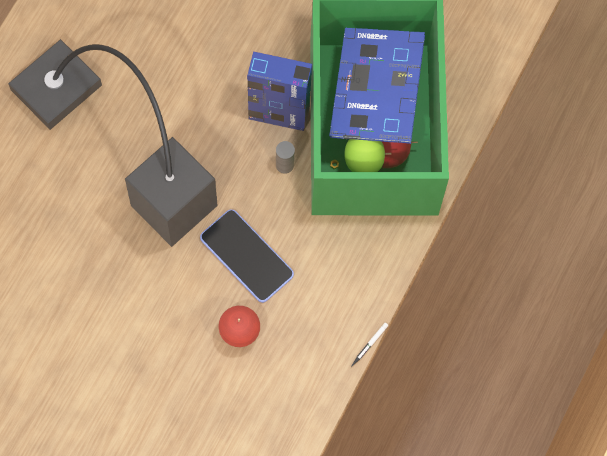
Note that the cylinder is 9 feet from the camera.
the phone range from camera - 9 feet
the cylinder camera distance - 9 feet
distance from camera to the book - 8.9 feet
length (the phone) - 0.5 feet
